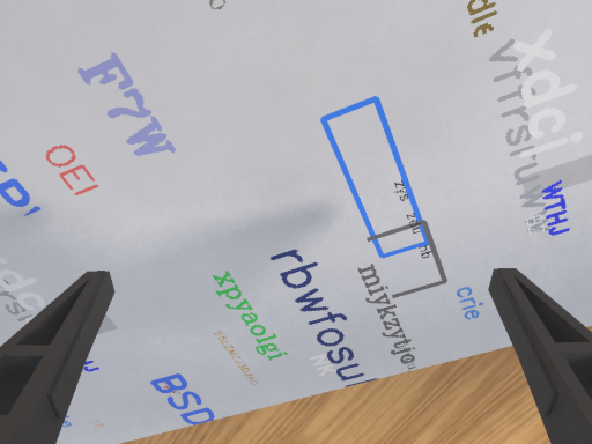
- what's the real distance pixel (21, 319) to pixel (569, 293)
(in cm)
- 19 cm.
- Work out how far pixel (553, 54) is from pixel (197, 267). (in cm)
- 11.9 cm.
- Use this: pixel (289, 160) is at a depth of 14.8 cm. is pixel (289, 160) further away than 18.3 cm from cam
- No.
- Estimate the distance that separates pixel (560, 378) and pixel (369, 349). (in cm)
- 11.4 cm.
